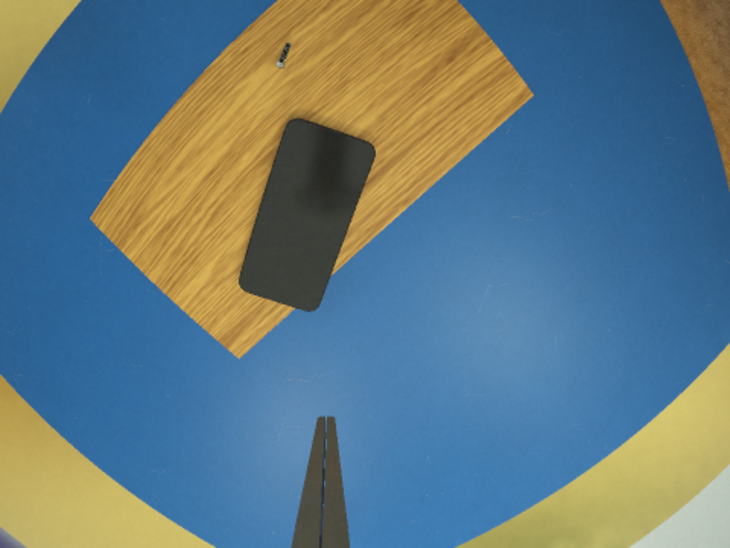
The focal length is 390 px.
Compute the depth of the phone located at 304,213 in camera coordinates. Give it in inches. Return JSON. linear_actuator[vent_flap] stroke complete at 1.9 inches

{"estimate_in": 12.5}

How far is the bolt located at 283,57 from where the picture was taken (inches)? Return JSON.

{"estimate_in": 10.8}

